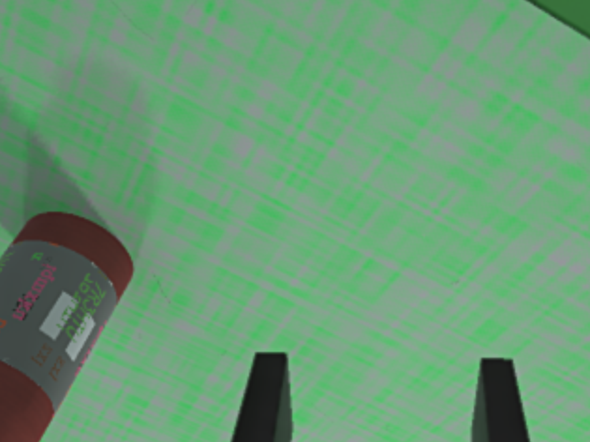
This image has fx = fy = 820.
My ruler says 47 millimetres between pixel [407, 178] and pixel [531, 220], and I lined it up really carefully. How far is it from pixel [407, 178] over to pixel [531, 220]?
47 millimetres
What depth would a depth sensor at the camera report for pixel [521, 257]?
301 millimetres
